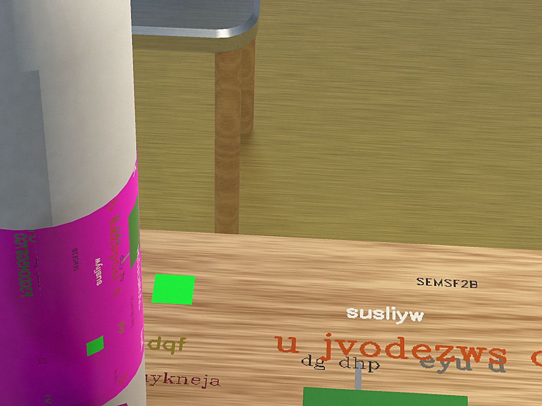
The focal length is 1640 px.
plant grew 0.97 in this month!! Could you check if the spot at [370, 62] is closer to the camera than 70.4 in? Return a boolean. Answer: false
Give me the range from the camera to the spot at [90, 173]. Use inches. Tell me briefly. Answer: Roughly 24.7 in from the viewpoint.
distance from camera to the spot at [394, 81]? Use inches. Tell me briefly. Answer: Approximately 92.5 in.
